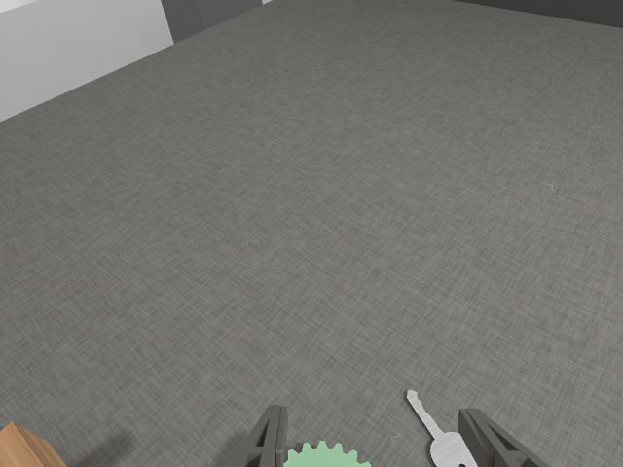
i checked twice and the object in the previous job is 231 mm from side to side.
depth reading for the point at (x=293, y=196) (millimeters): 352
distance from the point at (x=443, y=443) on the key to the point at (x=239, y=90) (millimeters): 425
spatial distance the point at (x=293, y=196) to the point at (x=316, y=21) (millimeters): 403
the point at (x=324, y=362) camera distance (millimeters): 245
